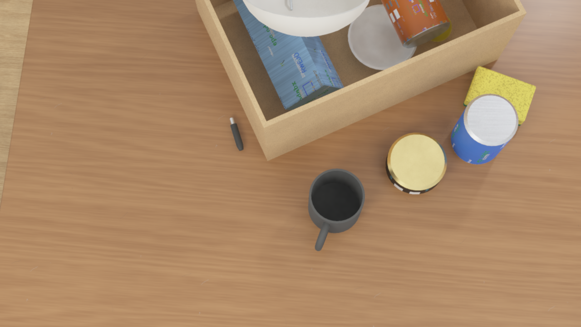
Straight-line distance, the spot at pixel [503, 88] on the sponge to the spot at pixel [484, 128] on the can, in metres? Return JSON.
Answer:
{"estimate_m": 0.13}
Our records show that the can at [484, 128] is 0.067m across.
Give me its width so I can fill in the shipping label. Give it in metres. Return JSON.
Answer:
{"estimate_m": 0.067}
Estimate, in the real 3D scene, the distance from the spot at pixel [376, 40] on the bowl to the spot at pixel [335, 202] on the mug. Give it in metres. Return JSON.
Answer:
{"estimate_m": 0.243}
